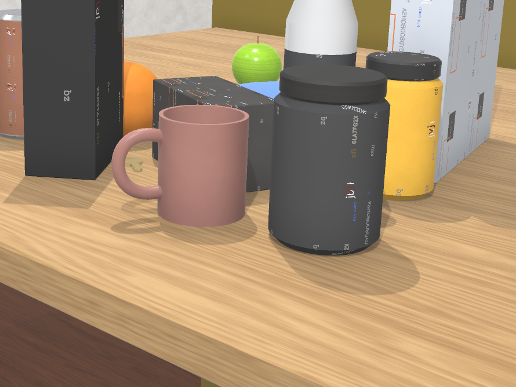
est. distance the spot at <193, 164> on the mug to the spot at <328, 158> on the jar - 11 centimetres
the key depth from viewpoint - 78 centimetres
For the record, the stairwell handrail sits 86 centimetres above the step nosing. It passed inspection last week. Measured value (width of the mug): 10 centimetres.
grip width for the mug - 10 centimetres
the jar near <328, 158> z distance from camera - 57 centimetres
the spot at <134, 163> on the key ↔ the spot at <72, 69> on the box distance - 11 centimetres
